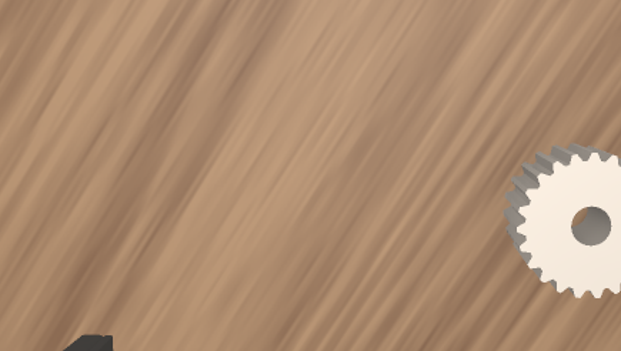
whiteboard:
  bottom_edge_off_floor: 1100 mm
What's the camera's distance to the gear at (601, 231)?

141 mm

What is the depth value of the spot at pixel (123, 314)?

168 mm

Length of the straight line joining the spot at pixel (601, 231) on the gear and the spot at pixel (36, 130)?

126 mm

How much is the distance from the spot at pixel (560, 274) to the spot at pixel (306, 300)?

58 mm

